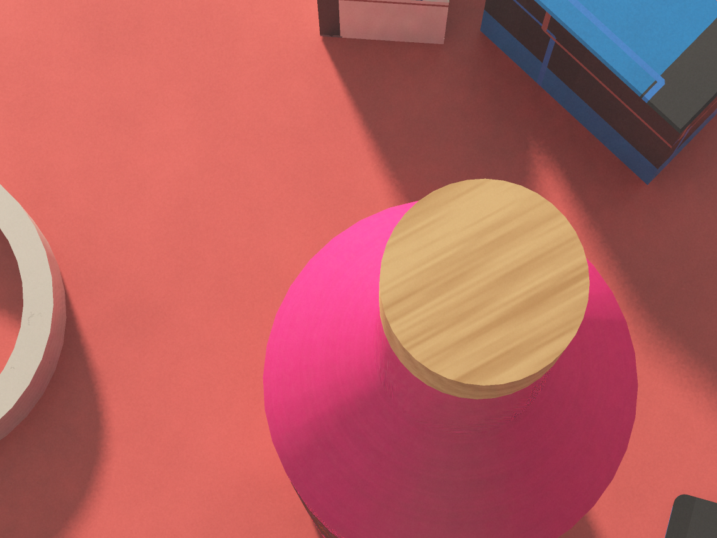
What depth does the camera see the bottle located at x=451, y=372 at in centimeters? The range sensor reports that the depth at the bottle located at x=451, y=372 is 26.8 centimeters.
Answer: 26.8 centimeters.
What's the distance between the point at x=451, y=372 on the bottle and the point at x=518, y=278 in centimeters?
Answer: Around 1.7 centimeters.
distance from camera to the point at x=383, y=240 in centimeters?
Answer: Around 36.5 centimeters.
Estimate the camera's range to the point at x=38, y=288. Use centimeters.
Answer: Around 55.2 centimeters.
